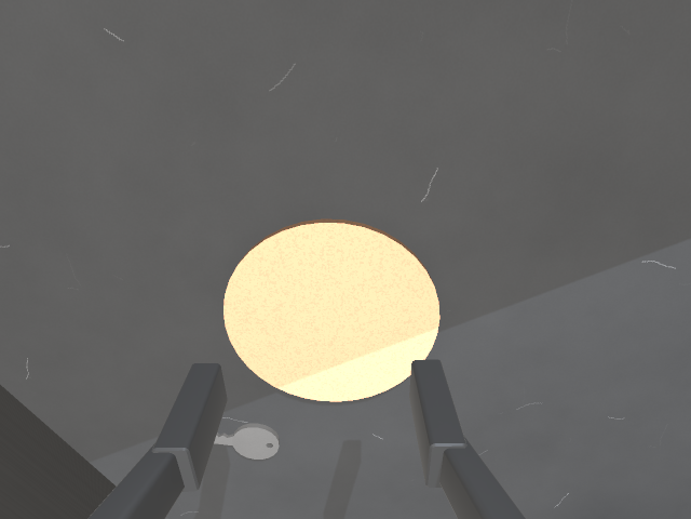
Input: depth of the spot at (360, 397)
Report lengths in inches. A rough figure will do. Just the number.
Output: 9
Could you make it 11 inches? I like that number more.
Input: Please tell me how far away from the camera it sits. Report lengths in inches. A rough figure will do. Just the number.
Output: 9
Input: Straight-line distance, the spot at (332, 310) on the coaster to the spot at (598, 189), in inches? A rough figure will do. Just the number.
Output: 5
